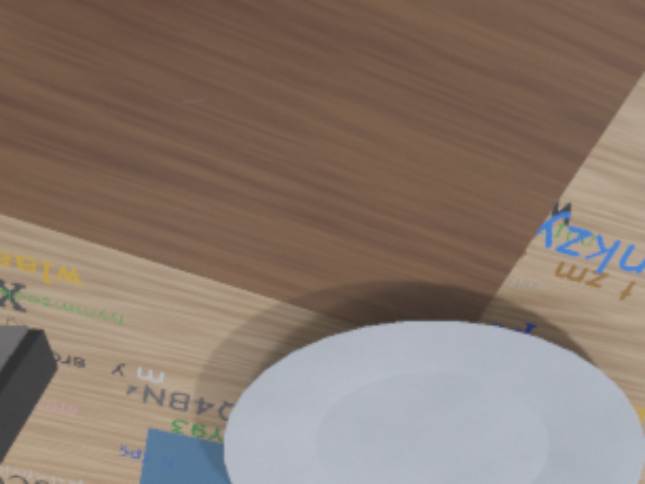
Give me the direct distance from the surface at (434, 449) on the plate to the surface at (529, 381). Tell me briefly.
approx 9.1 cm

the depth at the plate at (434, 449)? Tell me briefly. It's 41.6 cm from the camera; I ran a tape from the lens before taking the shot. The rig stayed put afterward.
The camera is 41.6 cm from the plate at (434, 449).

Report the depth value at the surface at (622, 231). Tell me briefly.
The camera is 29.9 cm from the surface at (622, 231).

